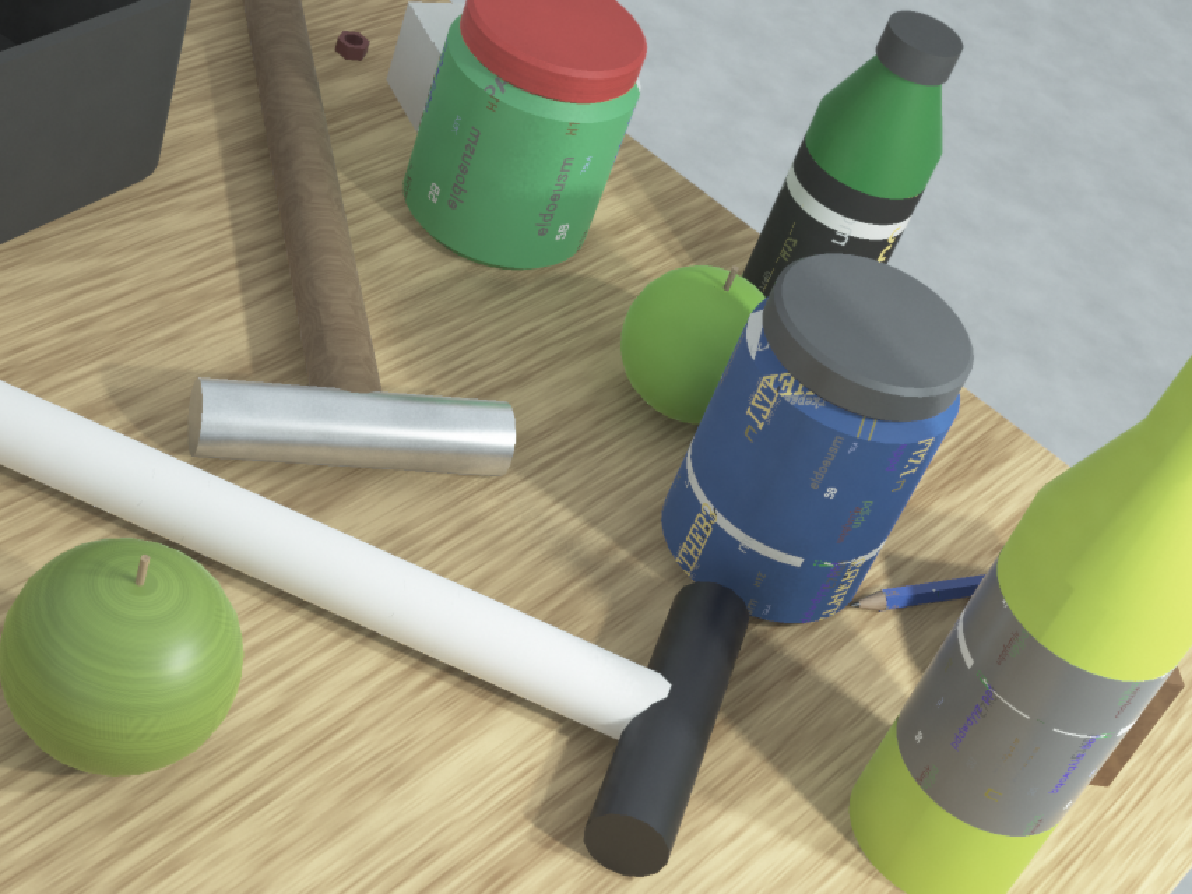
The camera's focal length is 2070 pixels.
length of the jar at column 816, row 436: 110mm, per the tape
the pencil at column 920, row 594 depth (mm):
672
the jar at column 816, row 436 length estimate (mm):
110
